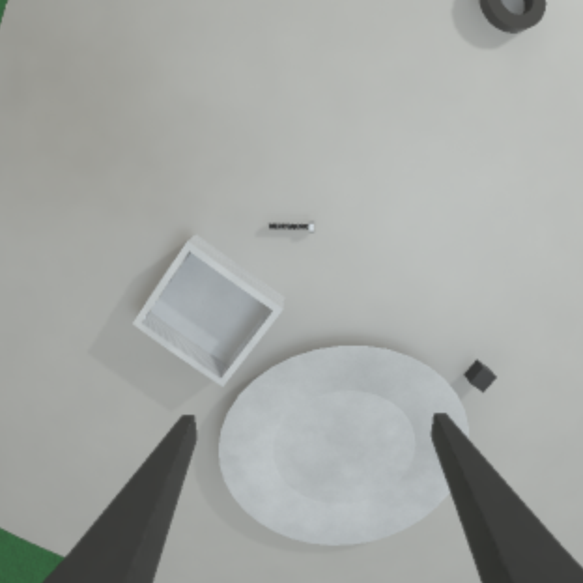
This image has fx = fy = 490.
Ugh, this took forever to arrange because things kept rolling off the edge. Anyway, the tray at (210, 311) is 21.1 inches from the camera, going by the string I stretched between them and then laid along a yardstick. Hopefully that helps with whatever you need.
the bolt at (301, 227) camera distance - 19.8 inches
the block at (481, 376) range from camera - 20.9 inches
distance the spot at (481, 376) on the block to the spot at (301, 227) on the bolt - 10.4 inches
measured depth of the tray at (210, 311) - 21.1 inches
